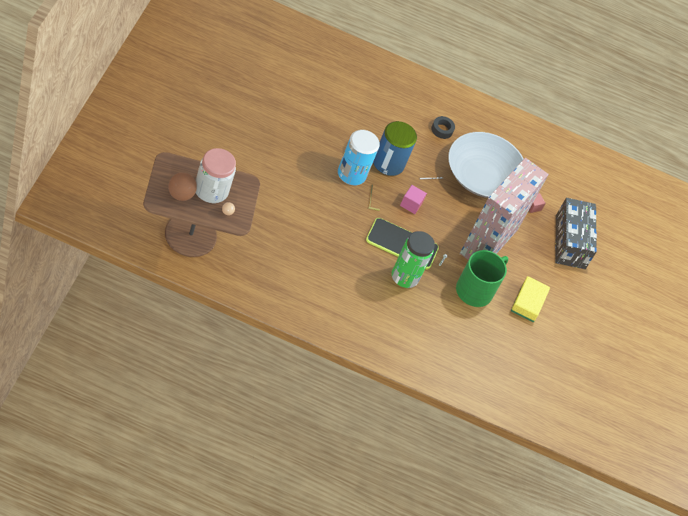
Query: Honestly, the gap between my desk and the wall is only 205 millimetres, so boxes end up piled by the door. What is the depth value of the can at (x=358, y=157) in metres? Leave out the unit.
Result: 3.59
